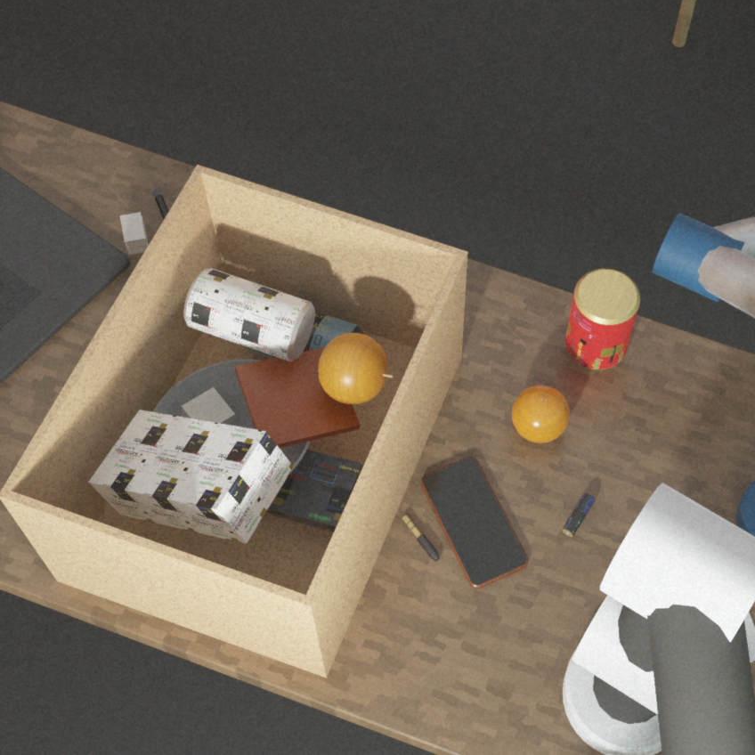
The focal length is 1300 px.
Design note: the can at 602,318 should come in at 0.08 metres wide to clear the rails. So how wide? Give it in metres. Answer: About 0.07 metres
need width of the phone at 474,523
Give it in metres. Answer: About 0.07 metres
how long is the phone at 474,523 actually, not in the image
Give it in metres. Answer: About 0.14 metres
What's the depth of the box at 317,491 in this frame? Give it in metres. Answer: About 1.37 metres
